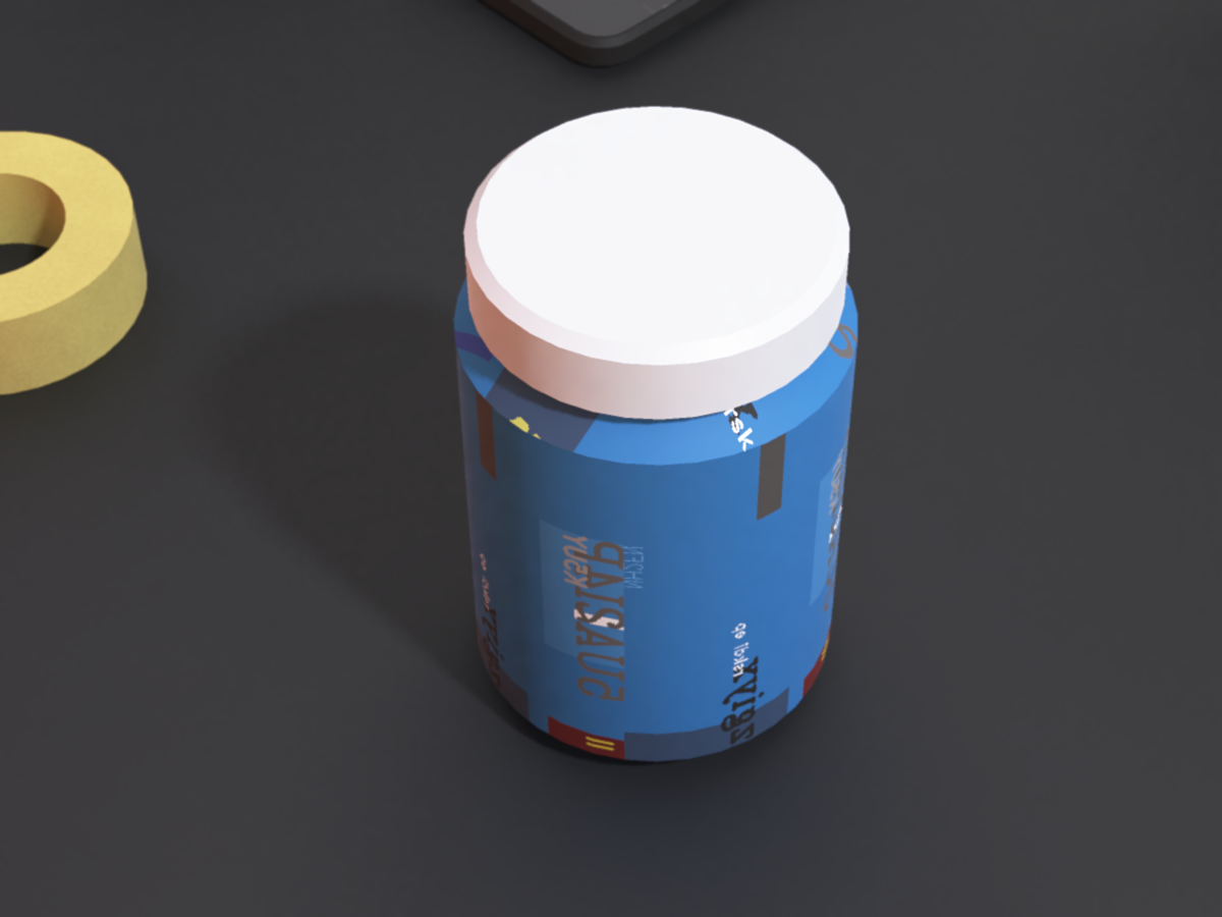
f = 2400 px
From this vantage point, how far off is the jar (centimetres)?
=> 35
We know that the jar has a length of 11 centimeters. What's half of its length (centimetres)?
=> 5.5
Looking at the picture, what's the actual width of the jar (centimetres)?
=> 6.1
